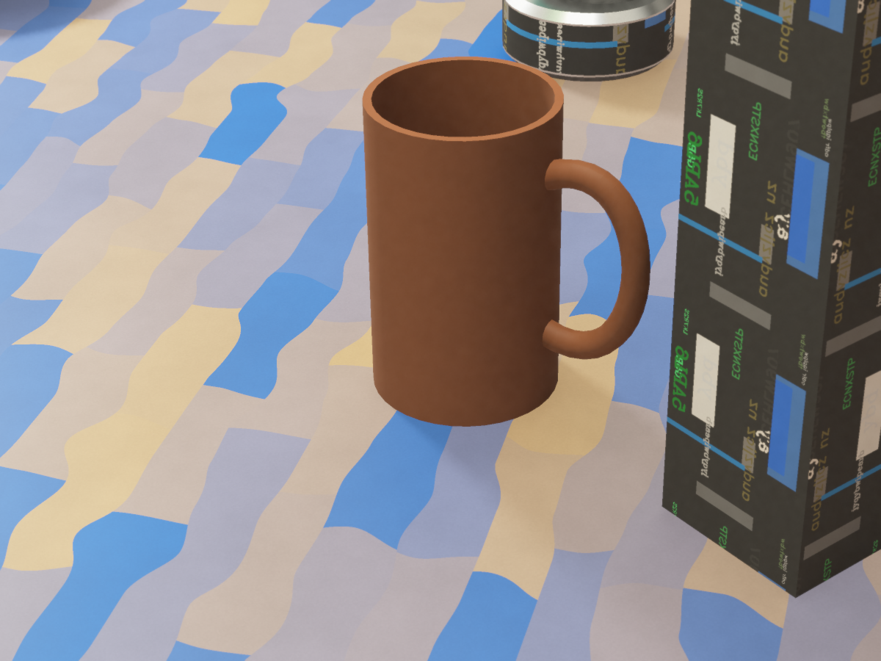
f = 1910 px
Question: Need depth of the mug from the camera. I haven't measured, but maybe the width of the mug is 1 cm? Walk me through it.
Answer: Physical span ≈ 9.7 cm
Opposite edges: (368, 245), (646, 234)
Span in pixels = √((646 − 368)² + (245 − 234)²) = 278 px
Depth = focal length × physical span ÷ span in pixels = 1910 × 9.7 ÷ 278 = 66.6 cm
